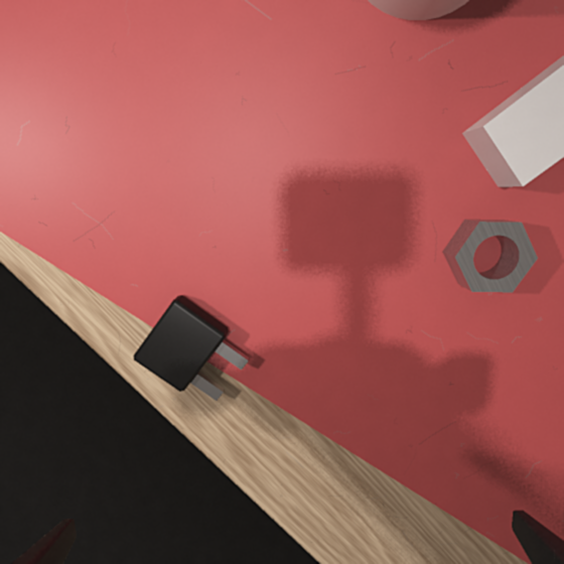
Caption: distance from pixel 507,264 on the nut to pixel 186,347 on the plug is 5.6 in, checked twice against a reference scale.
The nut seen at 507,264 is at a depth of 7 in.
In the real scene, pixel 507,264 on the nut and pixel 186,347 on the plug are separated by 5.6 in, point to point.
